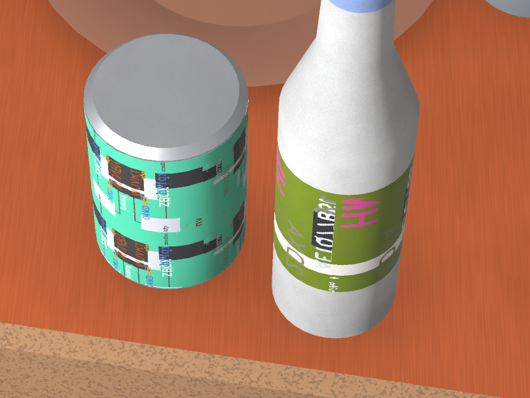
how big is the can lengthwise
About 12.6 cm.
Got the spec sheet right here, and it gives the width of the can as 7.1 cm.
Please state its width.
7.1 cm wide.
